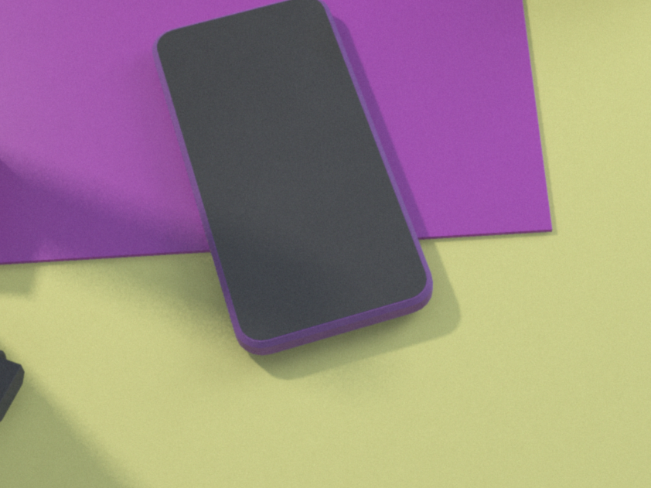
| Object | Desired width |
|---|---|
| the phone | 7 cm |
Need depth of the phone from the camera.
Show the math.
True size ≈ 6.8 cm
Endpoints: (195, 199), (381, 144)
Apparent size = √((381 − 195)² + (199 − 144)²) = 194 px
Focal length ≈ 1580 px
Distance = focal length × true size ÷ apparent size = 1580 × 6.8 ÷ 194 = 55.4 cm
